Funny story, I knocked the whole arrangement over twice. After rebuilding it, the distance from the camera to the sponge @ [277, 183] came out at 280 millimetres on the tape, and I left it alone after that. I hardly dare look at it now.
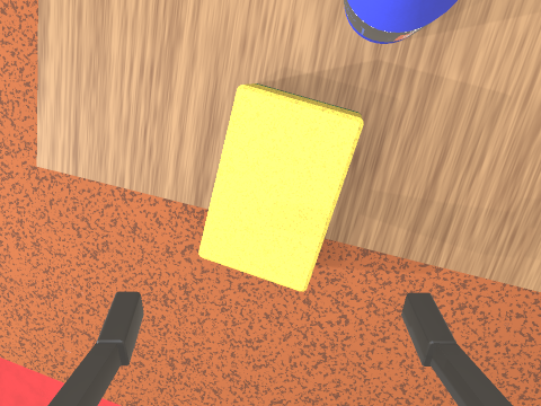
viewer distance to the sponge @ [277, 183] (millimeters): 280
